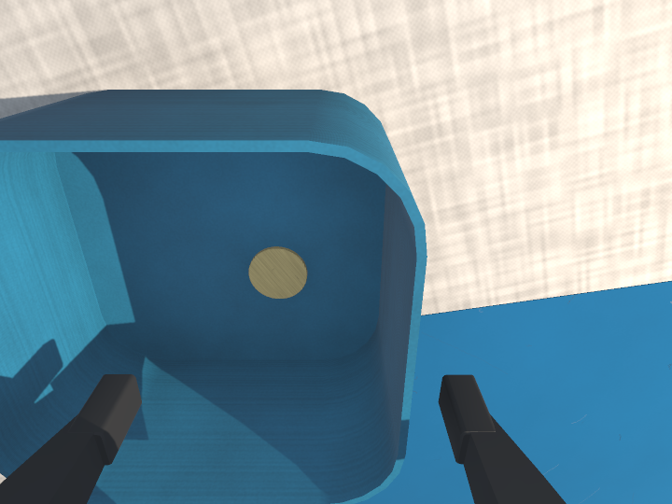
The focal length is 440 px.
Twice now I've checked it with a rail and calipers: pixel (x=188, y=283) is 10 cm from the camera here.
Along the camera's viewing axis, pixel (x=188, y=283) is 10 cm out.
